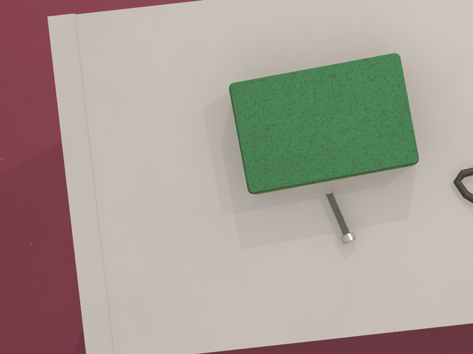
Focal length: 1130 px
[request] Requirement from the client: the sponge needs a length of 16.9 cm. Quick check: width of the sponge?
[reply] 6 cm
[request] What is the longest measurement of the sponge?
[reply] 9.2 cm
